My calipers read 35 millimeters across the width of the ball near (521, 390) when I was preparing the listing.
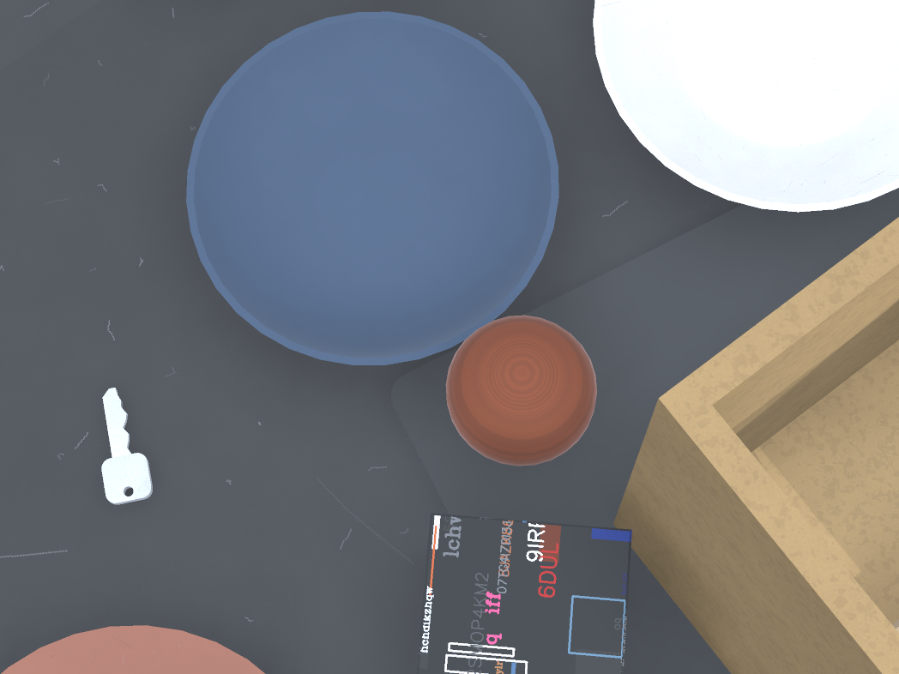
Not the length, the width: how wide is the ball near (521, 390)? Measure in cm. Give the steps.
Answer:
Real span = 3.5 cm (your figure)
So the width is 3.5 cm.
